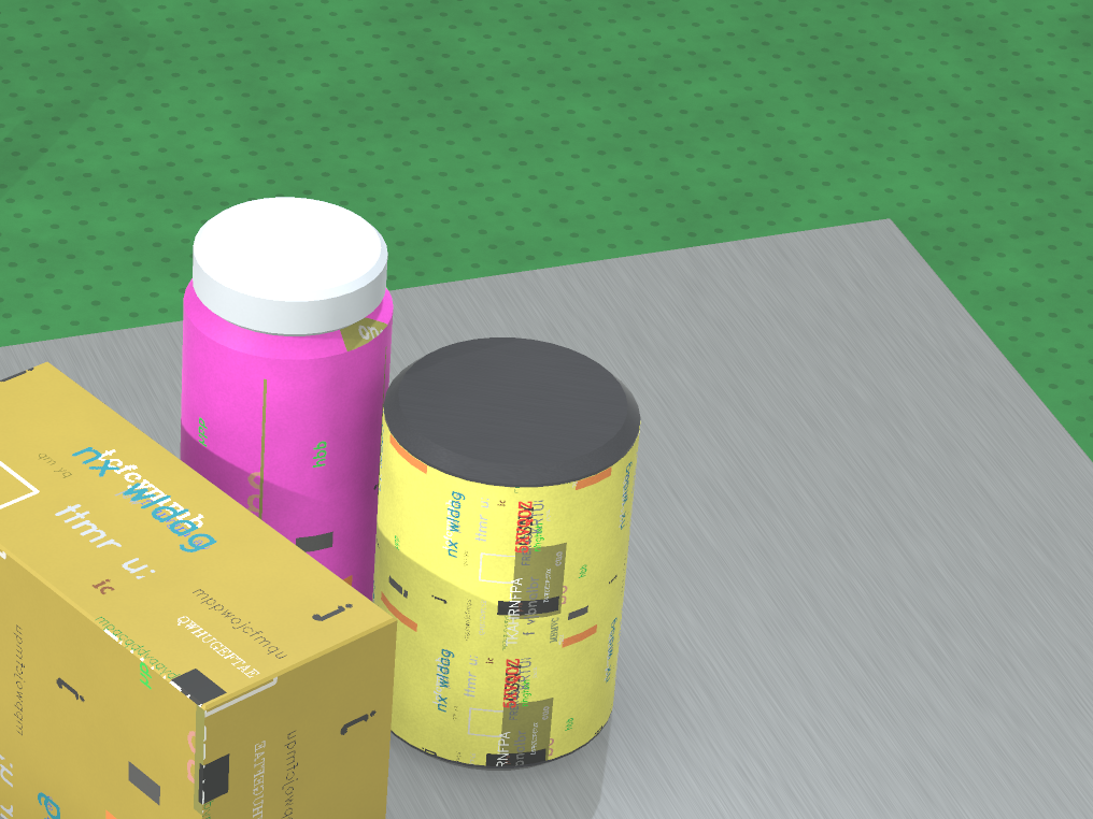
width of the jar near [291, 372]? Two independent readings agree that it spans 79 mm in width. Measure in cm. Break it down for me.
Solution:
True span = 7.9 cm (your figure)
There's nothing to calculate: the width is 7.9 cm.
